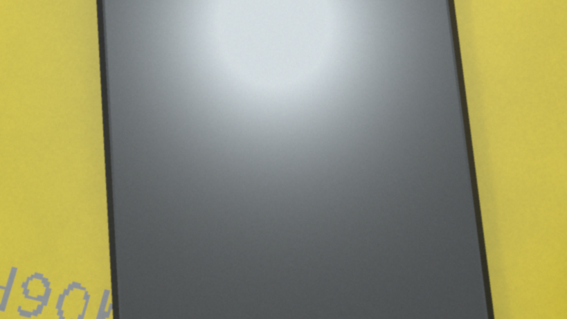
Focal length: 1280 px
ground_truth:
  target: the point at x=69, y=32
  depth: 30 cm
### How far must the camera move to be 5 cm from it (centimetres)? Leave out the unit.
25

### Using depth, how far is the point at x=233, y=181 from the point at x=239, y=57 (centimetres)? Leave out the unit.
2.9

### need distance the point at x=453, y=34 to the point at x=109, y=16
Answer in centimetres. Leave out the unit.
7.8

